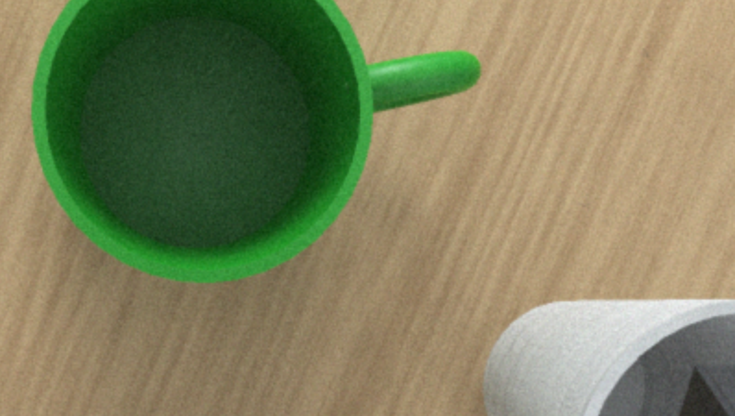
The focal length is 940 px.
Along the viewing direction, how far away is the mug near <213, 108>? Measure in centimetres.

28.9 cm

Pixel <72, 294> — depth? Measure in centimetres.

28.5 cm

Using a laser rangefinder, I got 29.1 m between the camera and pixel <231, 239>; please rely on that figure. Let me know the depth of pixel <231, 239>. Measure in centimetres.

I think there's been a mix-up: it looks like 29.1 cm, not 29.1 m.

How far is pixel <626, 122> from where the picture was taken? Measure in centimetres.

32.1 cm

